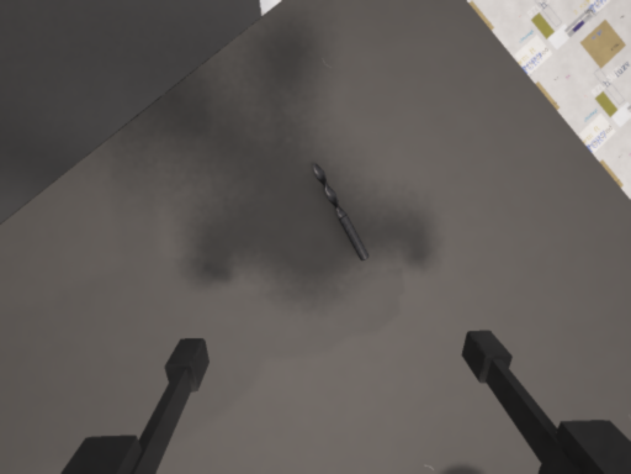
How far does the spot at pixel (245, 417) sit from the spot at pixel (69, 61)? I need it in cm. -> 39.2 cm.
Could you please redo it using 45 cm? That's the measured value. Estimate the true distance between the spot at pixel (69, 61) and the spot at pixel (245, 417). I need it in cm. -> 45 cm.
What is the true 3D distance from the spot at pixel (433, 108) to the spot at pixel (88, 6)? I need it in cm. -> 39 cm.
